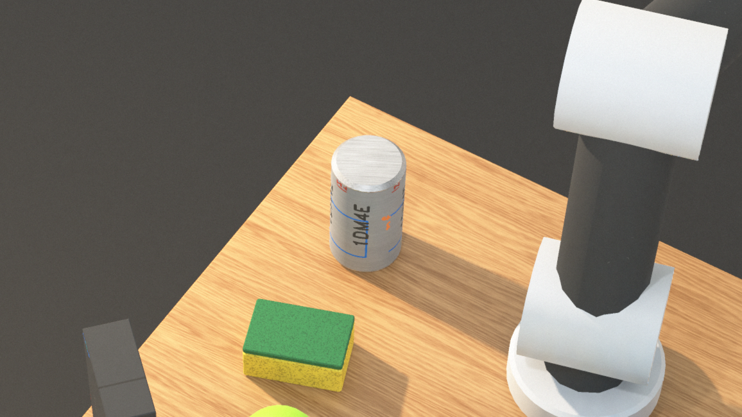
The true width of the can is 0.06 m.
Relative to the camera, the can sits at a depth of 1.91 m.
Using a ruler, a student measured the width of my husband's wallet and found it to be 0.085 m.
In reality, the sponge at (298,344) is 0.09 m wide.
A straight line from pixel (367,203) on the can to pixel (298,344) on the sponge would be 0.14 m long.
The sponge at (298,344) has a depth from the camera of 1.89 m.
